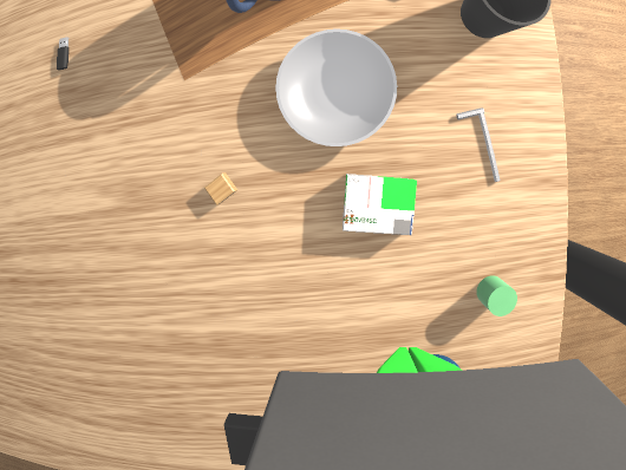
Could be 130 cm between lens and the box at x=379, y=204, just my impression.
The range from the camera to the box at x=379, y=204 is 36 cm.
